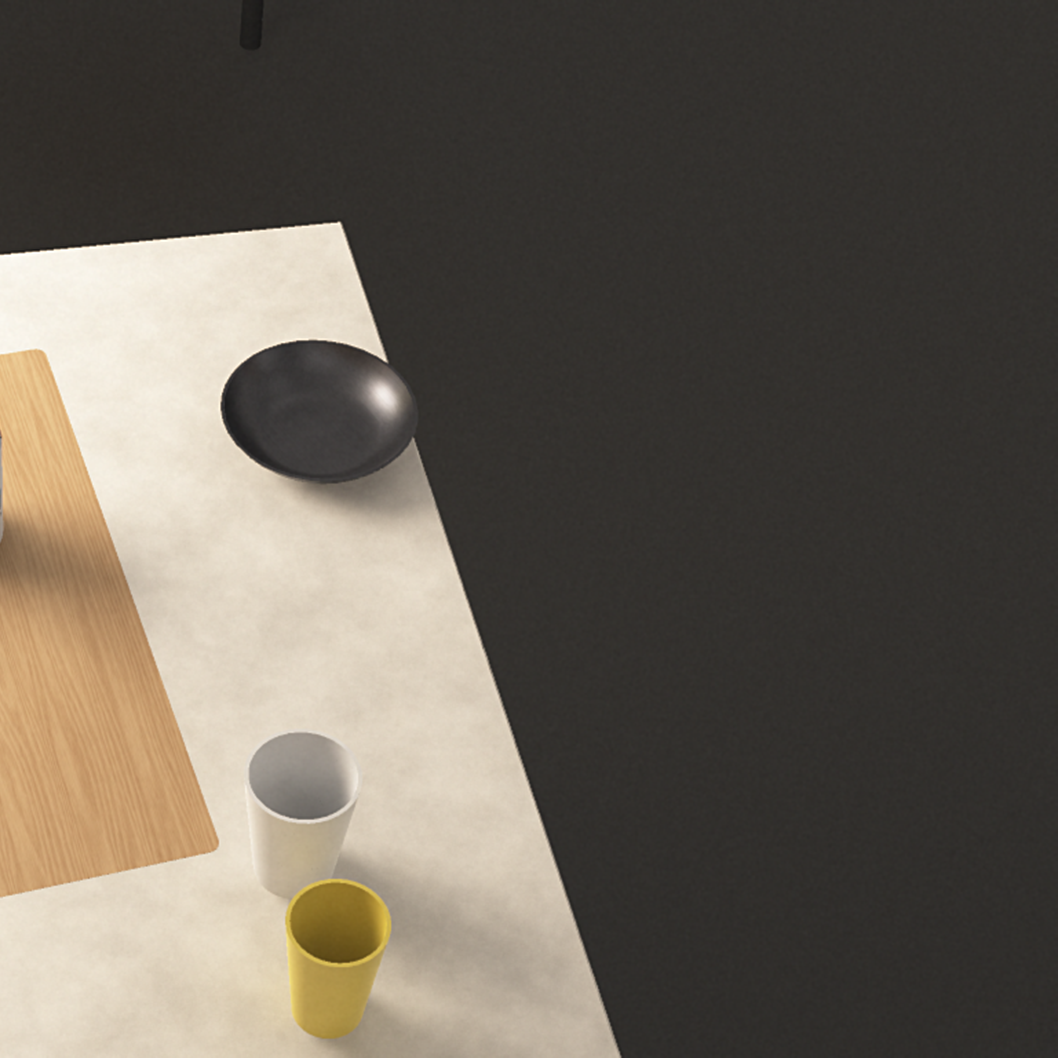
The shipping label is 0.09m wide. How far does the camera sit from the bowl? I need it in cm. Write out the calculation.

Physical size ≈ 15.8 cm
Opposite edges: (221, 411), (416, 411)
Size in pixels = 416 - 221 = 195 px
Focal length ≈ 2970 px
Depth = focal length · physical size / size in pixels = 2970 · 15.8 / 195 = 240.6 cm
